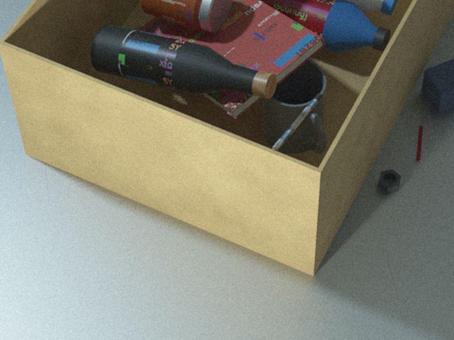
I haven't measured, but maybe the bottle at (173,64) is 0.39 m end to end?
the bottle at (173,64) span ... 0.24 m
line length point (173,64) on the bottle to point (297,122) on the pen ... 0.16 m
